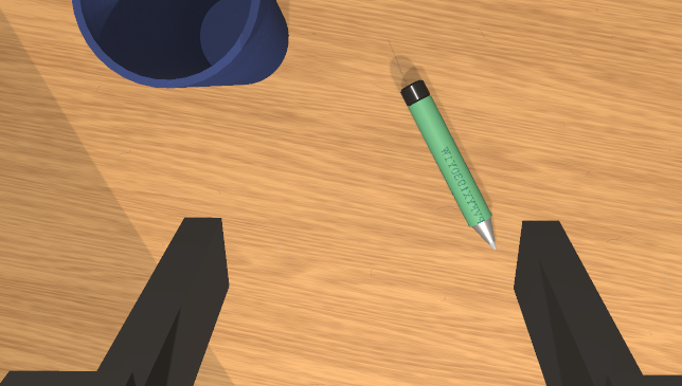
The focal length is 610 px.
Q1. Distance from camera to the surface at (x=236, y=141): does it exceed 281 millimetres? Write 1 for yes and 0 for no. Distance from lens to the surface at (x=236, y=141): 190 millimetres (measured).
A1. 0

